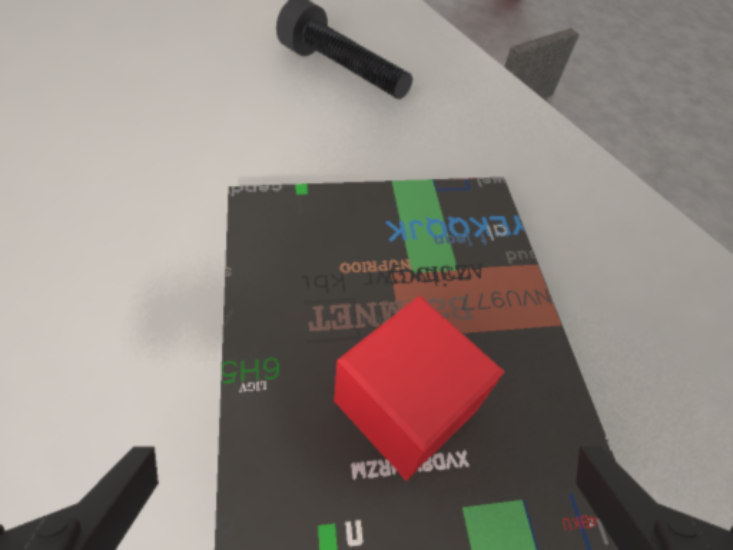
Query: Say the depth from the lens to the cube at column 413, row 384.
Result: 14.5 cm
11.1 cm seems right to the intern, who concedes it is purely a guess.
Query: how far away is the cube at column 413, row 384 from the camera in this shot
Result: 14.5 cm
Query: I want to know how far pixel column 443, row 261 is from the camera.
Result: 21.6 cm
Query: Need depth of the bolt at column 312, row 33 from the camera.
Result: 30.1 cm
